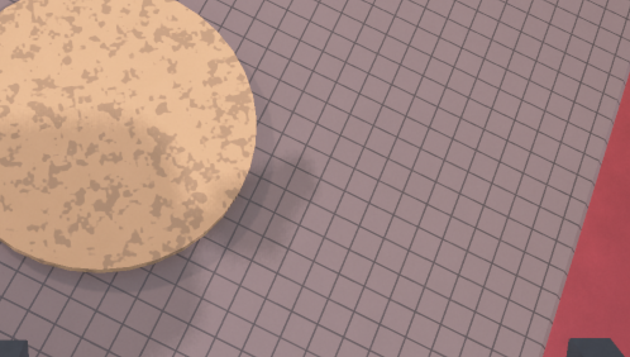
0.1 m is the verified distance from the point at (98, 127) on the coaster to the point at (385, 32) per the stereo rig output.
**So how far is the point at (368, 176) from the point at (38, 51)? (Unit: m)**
Roughly 0.11 m

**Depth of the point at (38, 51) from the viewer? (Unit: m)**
Roughly 0.27 m

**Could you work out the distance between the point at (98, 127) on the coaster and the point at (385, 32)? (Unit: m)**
0.1 m

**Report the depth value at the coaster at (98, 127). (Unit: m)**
Roughly 0.26 m

